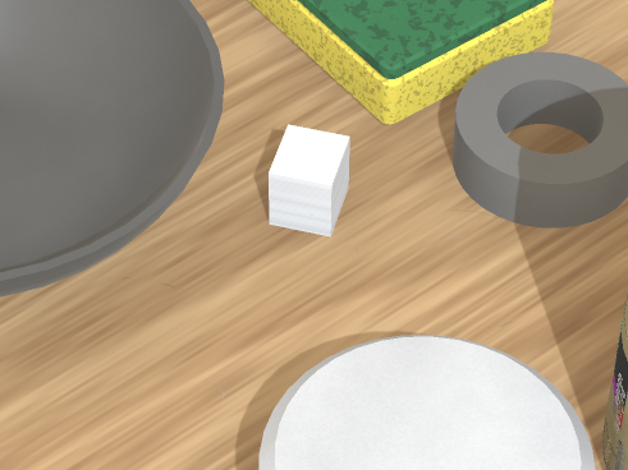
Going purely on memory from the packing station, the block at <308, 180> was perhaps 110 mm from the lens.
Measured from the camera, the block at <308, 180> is 622 mm away.
